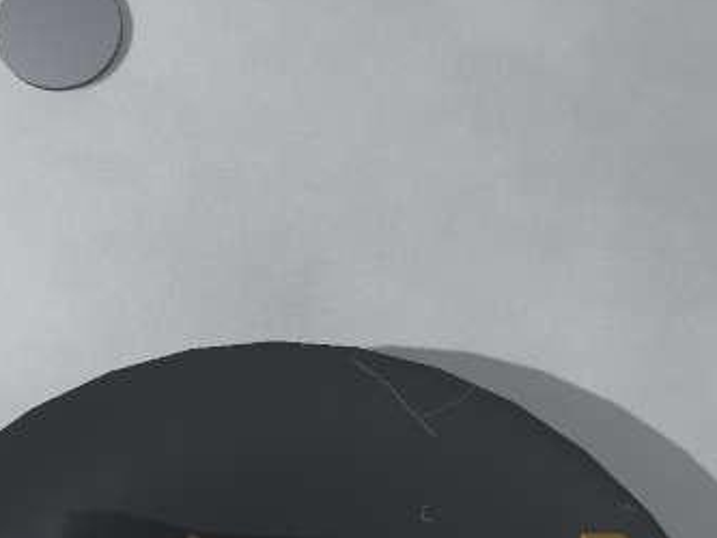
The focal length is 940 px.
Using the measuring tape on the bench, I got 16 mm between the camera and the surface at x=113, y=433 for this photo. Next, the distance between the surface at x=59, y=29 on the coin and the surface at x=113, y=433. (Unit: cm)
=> 7.9 cm
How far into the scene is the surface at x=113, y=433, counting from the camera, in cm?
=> About 15.6 cm, going by the photo. Is 16 mm a typo?
